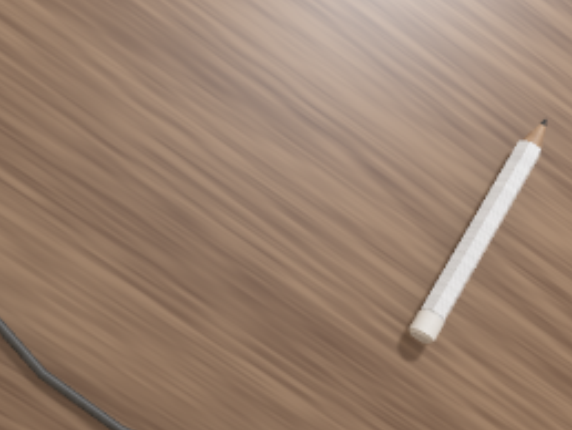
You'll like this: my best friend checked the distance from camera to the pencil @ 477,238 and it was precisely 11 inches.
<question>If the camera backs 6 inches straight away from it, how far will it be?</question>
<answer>17 inches.</answer>
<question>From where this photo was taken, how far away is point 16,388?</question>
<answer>9 inches.</answer>
